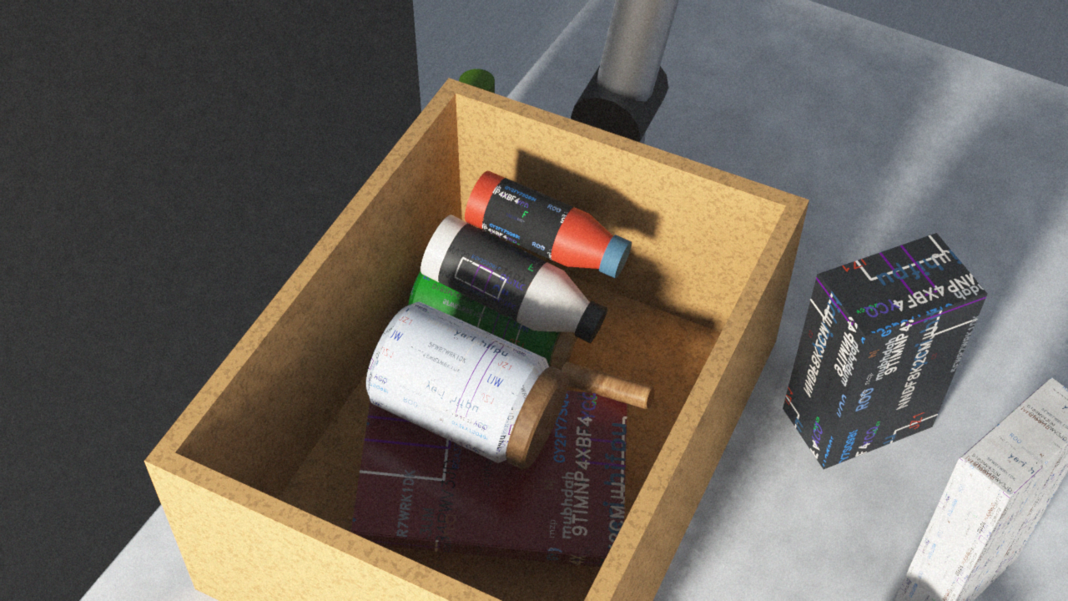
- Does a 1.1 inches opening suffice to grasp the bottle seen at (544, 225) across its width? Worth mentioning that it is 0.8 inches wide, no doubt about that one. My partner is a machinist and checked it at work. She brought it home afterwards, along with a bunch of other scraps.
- Yes
